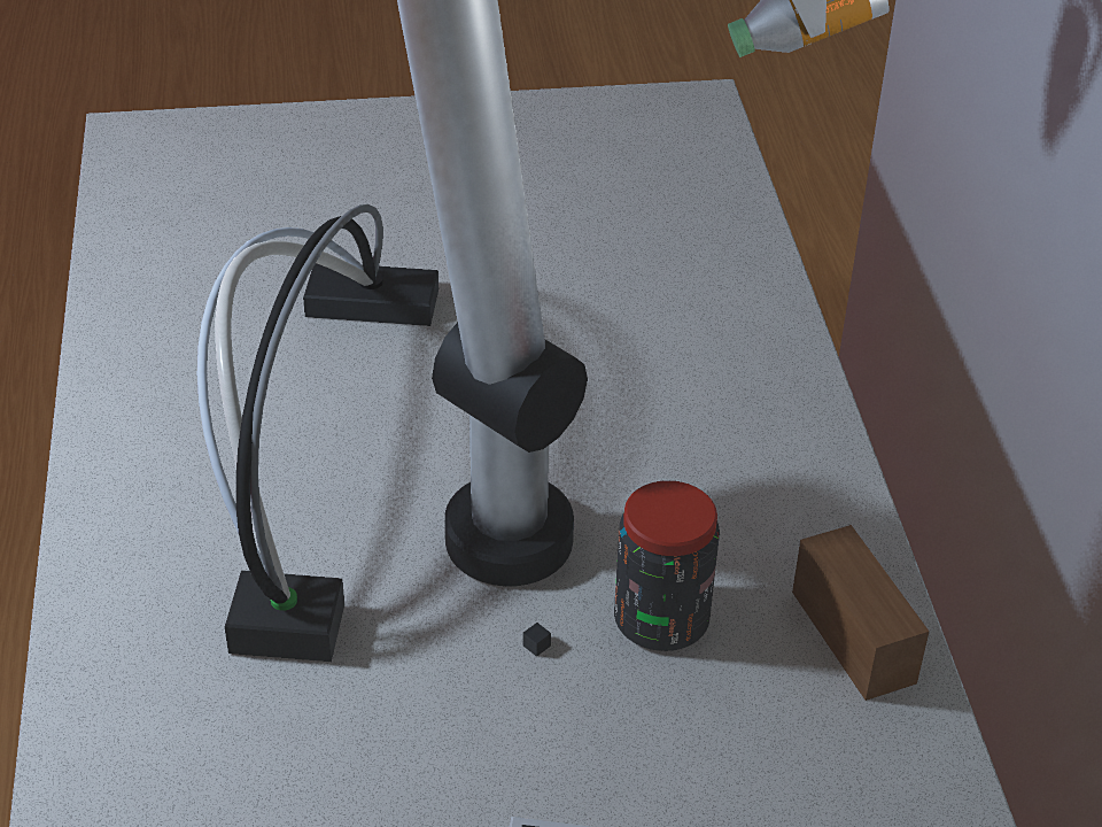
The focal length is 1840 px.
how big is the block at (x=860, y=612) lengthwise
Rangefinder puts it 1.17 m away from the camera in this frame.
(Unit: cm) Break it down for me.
Depth = 117.0 cm, as given
Opposite edges: (809, 536), (910, 685)
Size in the image = √((910 - 809)² + (685 - 536)²) = 180 px
True size = depth × size in the image / focal length = 117.0 × 180 / 1840 = 11.4 cm
